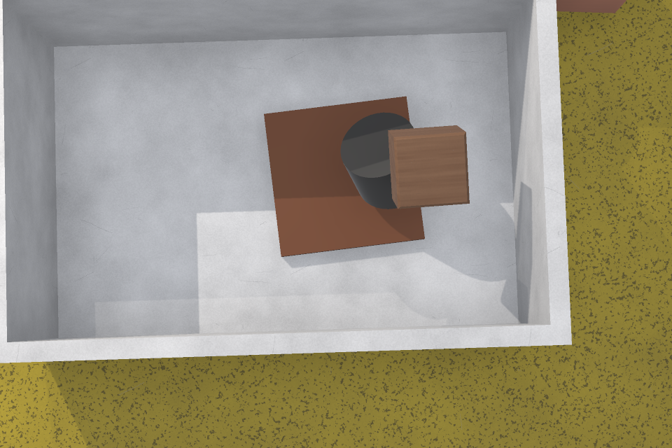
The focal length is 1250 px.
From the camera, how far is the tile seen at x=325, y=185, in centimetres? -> Approximately 75.8 centimetres.
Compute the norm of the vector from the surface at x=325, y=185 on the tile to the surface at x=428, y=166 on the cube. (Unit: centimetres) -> I get 10.7 centimetres.
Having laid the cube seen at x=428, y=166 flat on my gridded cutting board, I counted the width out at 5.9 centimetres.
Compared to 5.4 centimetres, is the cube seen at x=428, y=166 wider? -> Yes
